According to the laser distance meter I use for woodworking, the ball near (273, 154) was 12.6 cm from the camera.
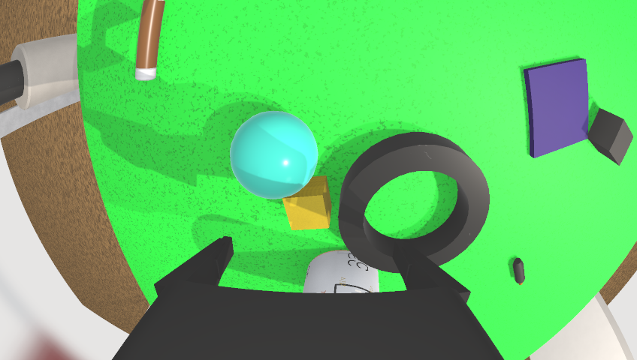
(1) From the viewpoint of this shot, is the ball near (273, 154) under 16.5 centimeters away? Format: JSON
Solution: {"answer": true}
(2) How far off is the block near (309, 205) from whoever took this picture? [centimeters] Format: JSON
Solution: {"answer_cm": 16.6}
